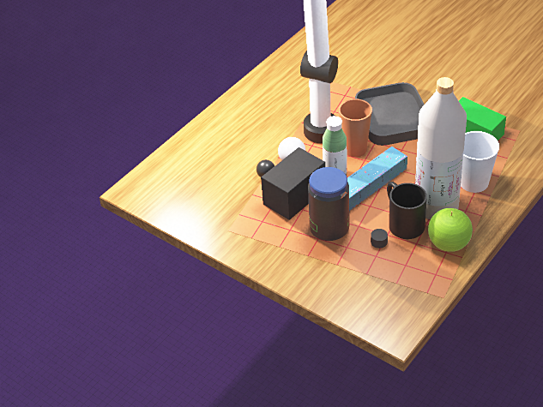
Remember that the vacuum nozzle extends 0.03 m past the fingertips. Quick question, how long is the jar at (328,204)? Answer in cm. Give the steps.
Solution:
Depth ≈ 207.8 cm
Edges: (328, 167), (328, 240)
Size in the image = 240 - 167 = 73 px
Focal length ≈ 1100 px
Actual size = depth · size in the image / focal length = 207.8 · 73 / 1100 = 13.8 cm
